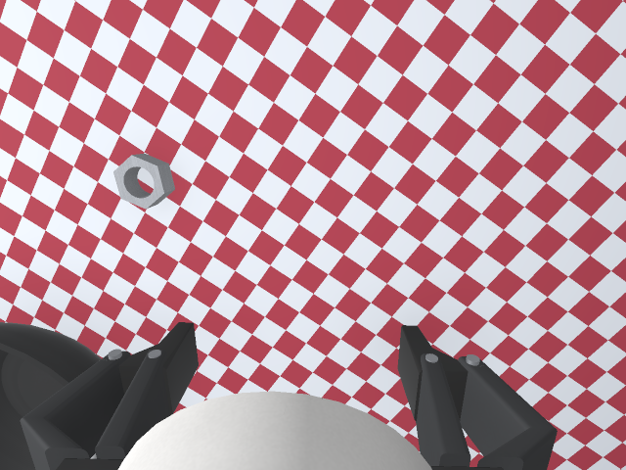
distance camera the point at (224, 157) 148 mm
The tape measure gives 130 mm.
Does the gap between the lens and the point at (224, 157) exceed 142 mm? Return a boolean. false
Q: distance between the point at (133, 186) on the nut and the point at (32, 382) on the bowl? 112 mm
